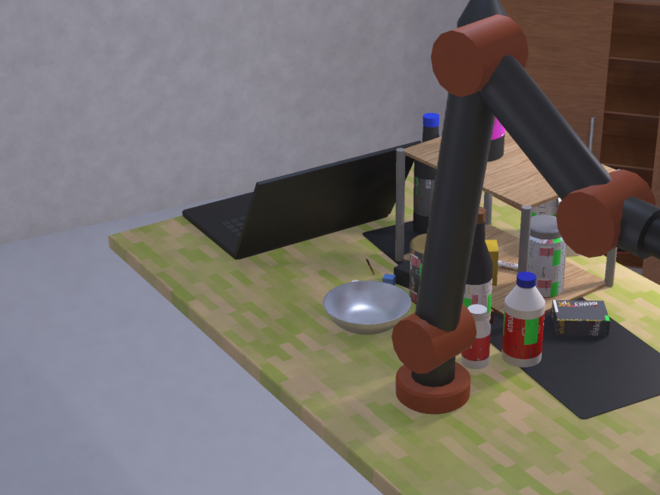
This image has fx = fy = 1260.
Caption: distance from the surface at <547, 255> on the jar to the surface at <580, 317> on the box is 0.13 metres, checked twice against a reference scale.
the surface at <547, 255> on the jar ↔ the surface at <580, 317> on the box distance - 0.13 metres
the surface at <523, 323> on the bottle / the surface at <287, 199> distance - 0.53 metres
